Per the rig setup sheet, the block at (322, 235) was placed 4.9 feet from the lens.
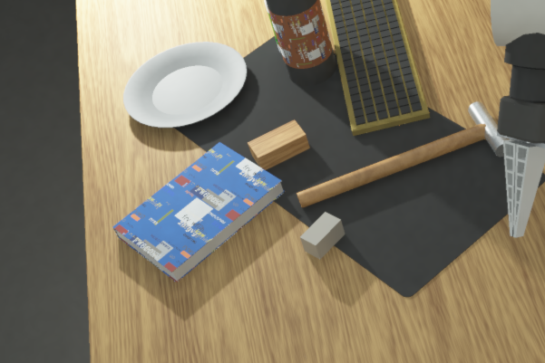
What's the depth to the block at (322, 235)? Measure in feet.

4.9 feet

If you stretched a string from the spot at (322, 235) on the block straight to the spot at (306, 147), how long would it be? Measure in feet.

approximately 0.7 feet

